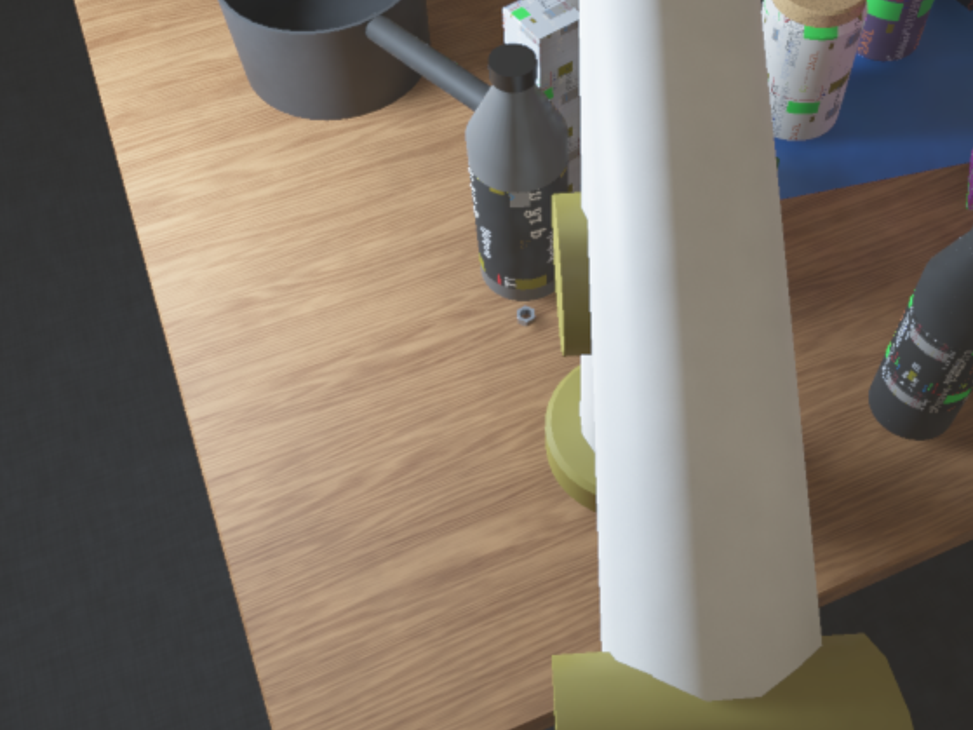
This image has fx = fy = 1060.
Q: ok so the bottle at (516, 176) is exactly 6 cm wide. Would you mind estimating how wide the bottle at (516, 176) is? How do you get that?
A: Real span ~ 6.0 cm, as given
There's nothing to calculate: the width is 6.0 cm.
